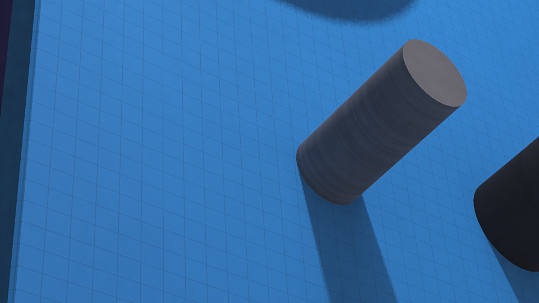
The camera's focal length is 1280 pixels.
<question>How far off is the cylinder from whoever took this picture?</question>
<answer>Around 59.9 centimeters.</answer>
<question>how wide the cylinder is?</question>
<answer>Around 3.8 centimeters.</answer>
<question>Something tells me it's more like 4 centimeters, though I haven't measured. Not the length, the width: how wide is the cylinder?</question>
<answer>Around 3.8 centimeters.</answer>
